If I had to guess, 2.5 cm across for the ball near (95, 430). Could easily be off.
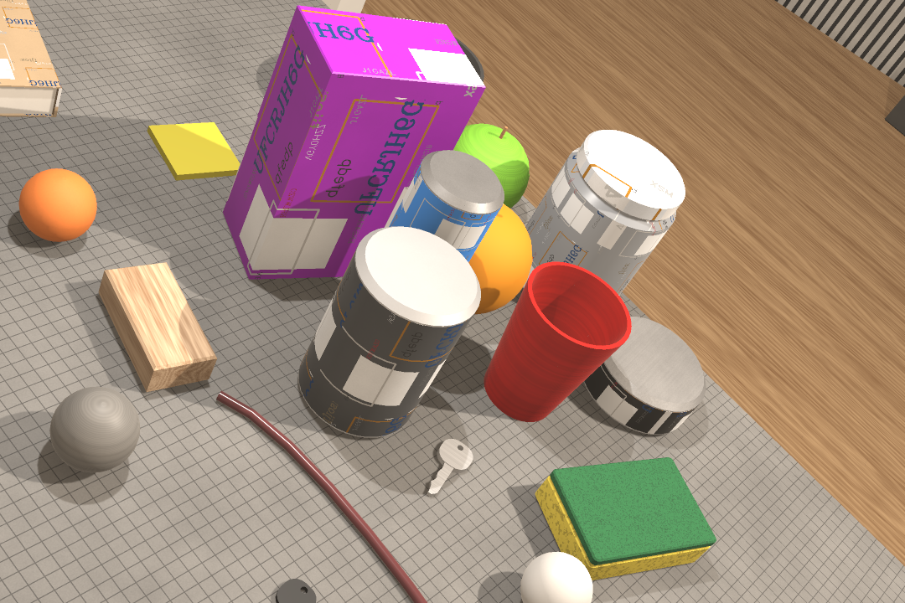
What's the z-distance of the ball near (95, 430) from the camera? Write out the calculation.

True size: about 4.2 cm
Edge pixels: (49, 430), (139, 430)
Size in pixels = 139 - 49 = 90 px
Focal length: about 1070 px
Distance = focal length * true size / size in pixels = 1070 * 4.2 / 90 = 49.9 cm
